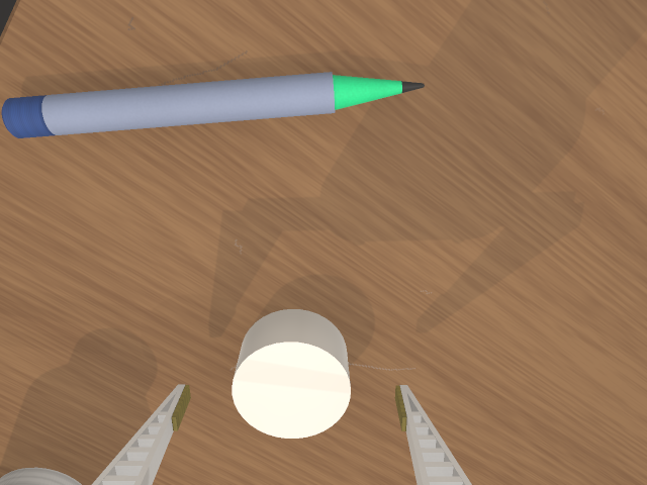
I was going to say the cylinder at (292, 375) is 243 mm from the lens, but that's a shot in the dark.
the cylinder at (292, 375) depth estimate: 181 mm
